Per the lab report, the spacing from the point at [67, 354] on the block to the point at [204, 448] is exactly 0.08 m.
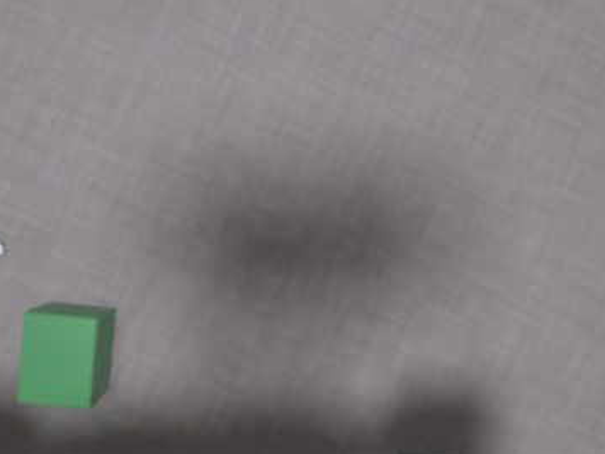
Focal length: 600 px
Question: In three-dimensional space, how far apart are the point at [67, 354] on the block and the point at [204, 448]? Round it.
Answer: 0.08 m

